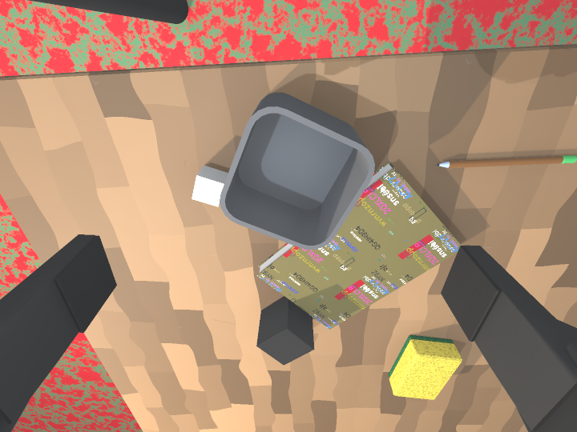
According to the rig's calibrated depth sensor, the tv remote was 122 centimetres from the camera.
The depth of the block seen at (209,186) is 28 centimetres.
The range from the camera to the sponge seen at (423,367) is 40 centimetres.
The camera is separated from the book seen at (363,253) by 32 centimetres.
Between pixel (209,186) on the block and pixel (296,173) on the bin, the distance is 8 centimetres.
